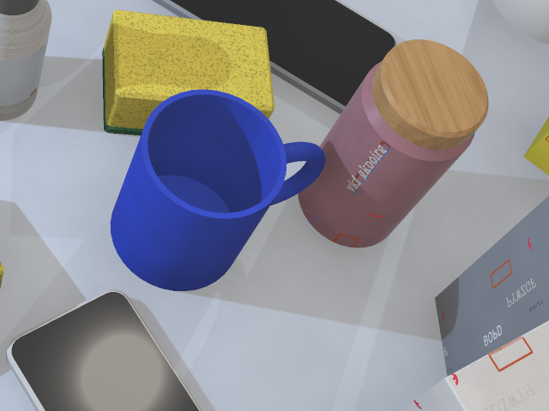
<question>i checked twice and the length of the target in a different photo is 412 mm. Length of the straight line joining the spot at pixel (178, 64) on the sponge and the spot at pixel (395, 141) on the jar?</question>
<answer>137 mm</answer>
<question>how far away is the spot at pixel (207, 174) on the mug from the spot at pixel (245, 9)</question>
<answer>129 mm</answer>
